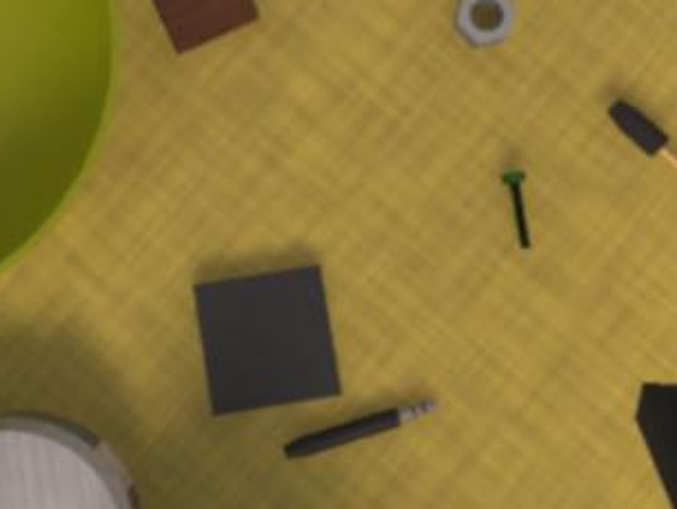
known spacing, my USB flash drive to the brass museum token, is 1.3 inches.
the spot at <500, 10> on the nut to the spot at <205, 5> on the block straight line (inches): 4
